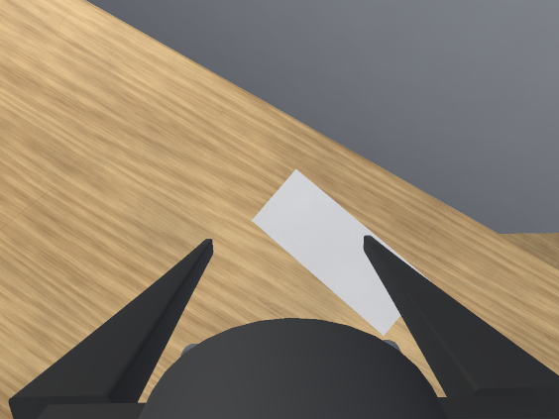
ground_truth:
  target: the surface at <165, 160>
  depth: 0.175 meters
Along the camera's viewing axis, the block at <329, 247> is 0.148 meters out.
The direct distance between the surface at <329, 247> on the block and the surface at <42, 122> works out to 0.171 meters.
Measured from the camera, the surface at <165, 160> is 0.175 meters away.
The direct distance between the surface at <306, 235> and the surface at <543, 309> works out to 0.118 meters.
